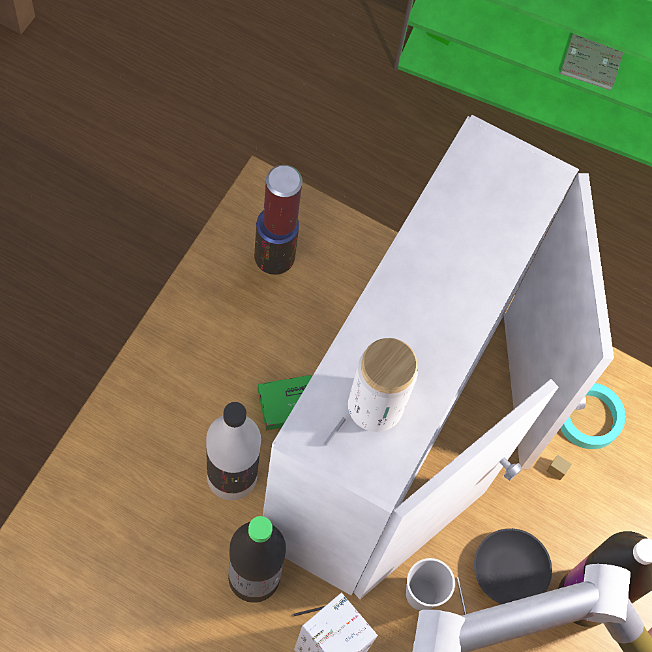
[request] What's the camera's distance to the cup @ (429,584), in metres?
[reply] 2 metres
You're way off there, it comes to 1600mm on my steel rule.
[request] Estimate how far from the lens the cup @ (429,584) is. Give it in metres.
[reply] 1.6 metres
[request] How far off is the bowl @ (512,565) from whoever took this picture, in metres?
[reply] 1.62 metres
